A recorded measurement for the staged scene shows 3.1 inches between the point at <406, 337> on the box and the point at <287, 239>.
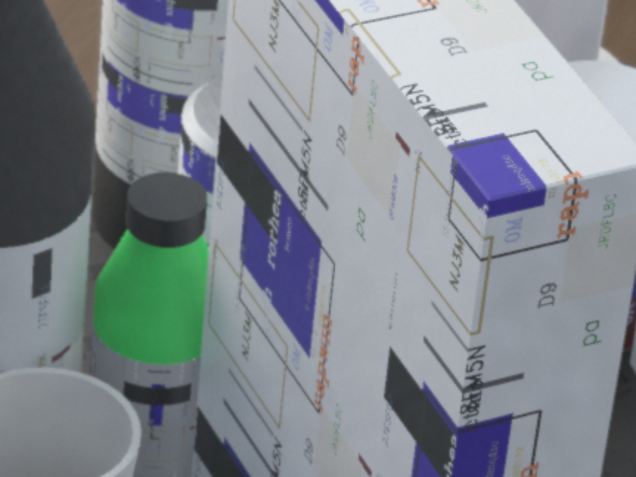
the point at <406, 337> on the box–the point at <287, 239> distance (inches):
3.1
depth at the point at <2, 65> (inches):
43.2
